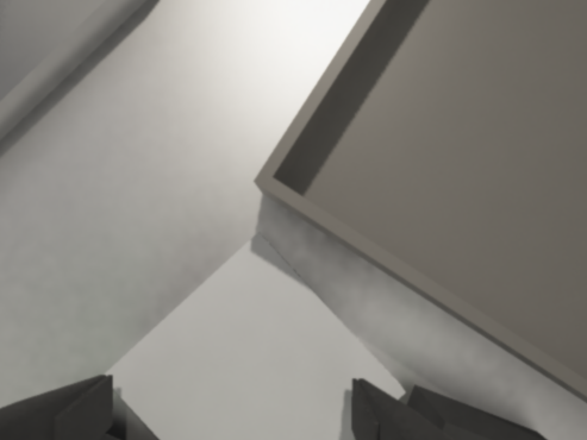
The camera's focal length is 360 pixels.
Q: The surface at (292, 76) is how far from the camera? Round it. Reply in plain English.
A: The camera is separated from the surface at (292, 76) by 15 cm.
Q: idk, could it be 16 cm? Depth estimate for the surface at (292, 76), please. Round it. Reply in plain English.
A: The range from the camera to the surface at (292, 76) is 15 cm.
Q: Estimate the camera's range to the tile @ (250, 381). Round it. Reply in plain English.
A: The range from the camera to the tile @ (250, 381) is 13 cm.
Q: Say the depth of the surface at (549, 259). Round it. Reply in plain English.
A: The distance from the camera to the surface at (549, 259) is 14 cm.
